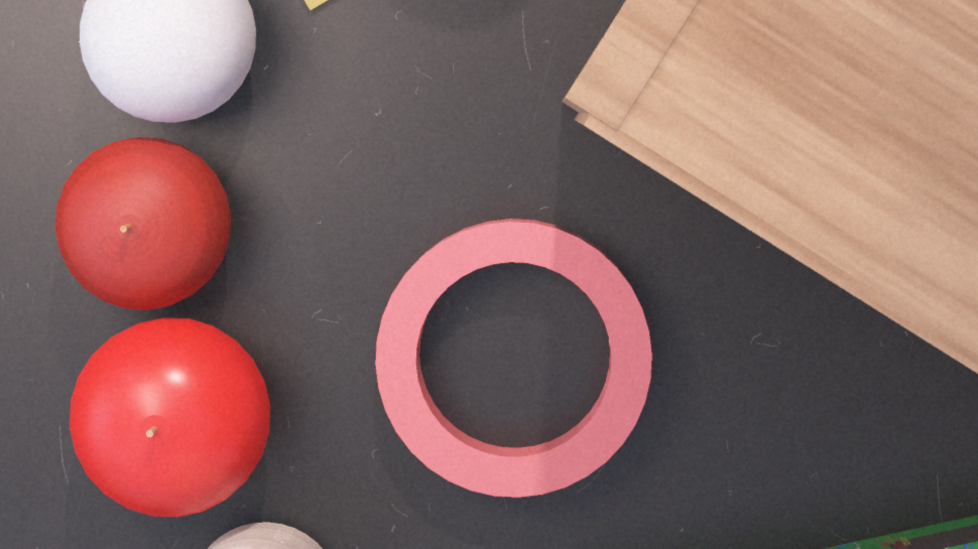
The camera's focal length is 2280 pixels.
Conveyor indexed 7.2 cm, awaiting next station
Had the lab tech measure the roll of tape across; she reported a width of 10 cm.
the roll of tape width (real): 10 cm
